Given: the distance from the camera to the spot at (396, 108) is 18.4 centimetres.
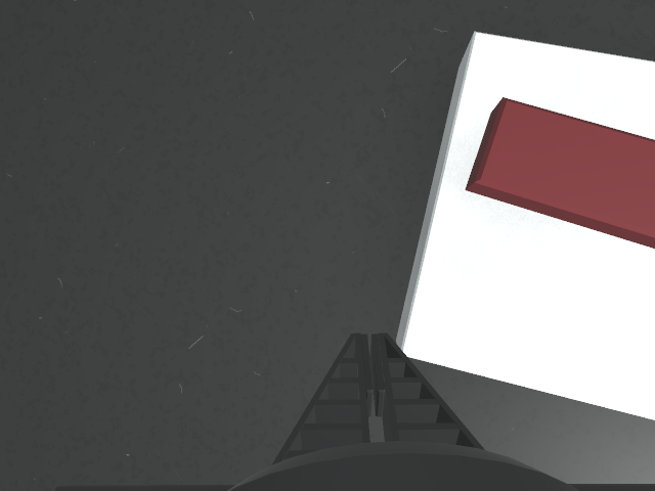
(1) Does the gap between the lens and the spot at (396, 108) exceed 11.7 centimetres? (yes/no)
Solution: yes
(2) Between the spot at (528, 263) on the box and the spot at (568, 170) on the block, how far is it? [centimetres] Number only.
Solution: 3.3
